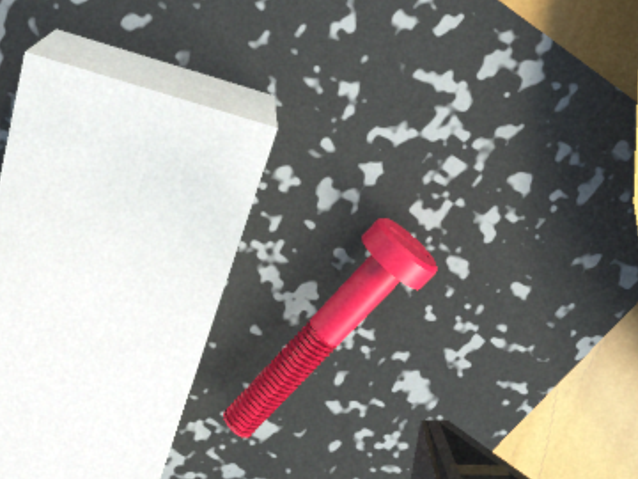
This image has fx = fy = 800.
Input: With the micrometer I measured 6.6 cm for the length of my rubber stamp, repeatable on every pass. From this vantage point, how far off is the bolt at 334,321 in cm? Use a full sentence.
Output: The depth of the bolt at 334,321 is 16 cm.
